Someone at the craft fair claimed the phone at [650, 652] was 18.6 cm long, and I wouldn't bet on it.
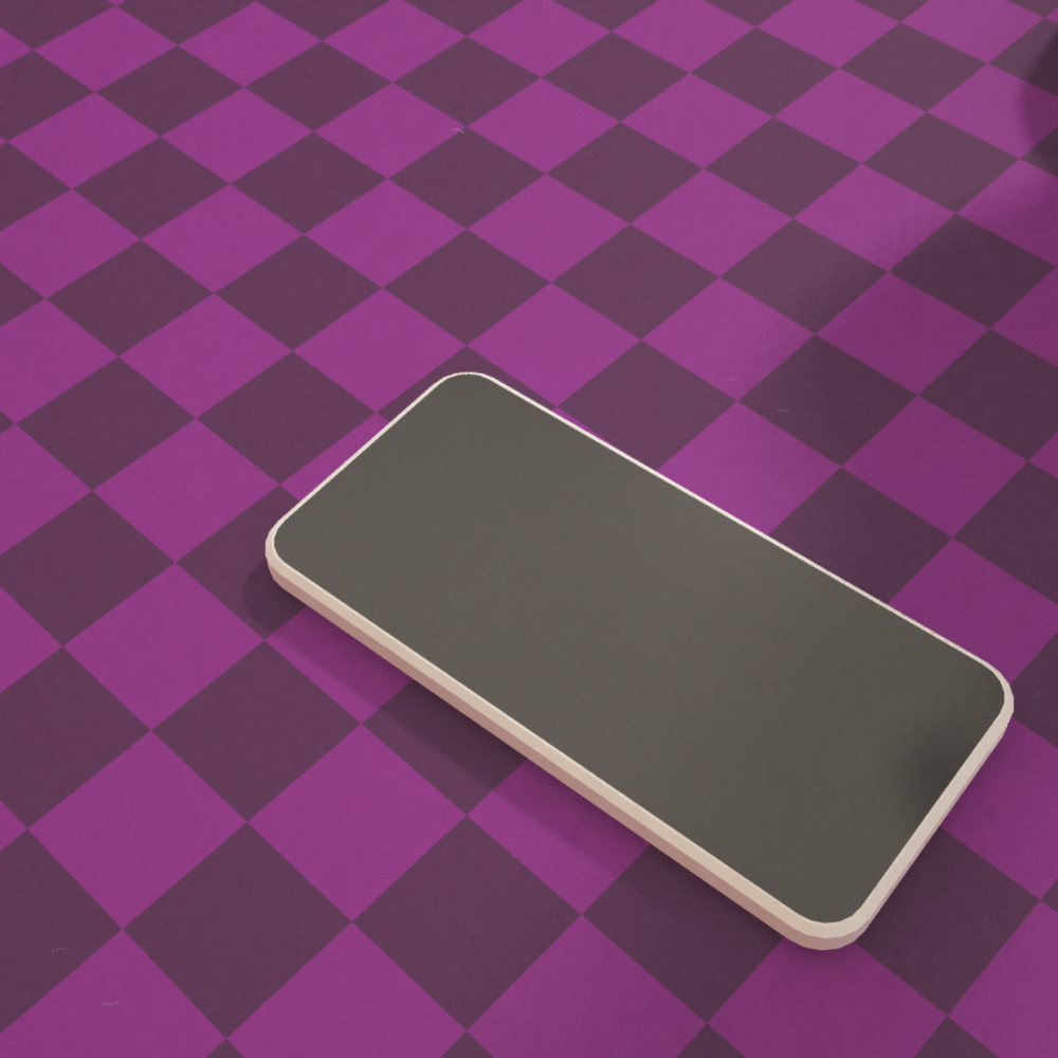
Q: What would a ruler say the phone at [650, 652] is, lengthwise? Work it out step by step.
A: Depth: about 30.9 cm
Endpoints: (369, 441), (933, 833)
Size in the image = sqrt((933 - 369)^2 + (833 - 441)^2) = 687 px
Focal length: about 1570 px
Real size = depth * size in the image / focal length = 30.9 * 687 / 1570 = 13.5 cm
